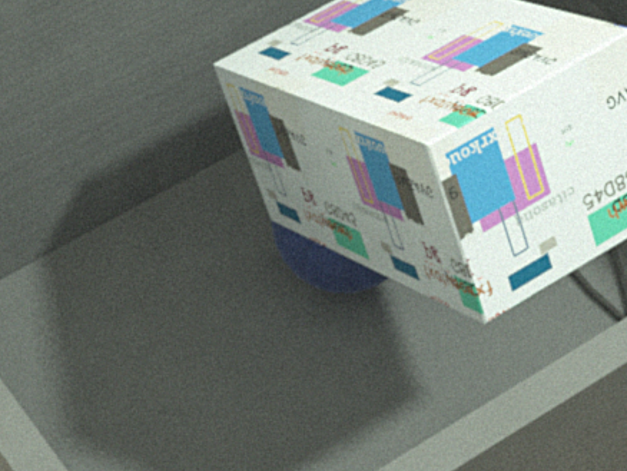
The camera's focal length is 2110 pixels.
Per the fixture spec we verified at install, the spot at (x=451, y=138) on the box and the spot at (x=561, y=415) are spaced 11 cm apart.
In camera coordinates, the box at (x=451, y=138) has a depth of 64 cm.
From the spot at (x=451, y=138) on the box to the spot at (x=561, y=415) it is 11 cm.
